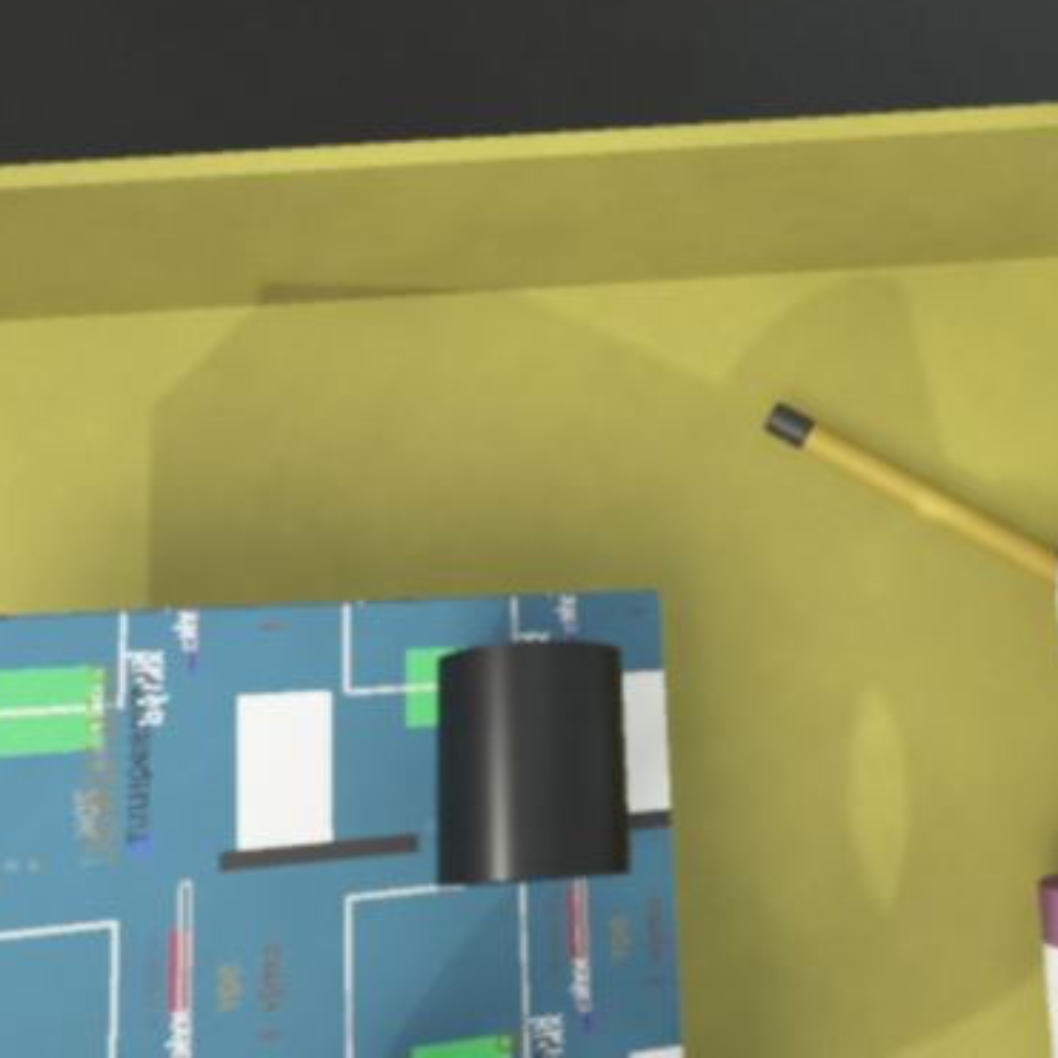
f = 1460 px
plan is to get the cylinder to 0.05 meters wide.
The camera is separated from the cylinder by 0.323 meters.
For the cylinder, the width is 0.043 meters.
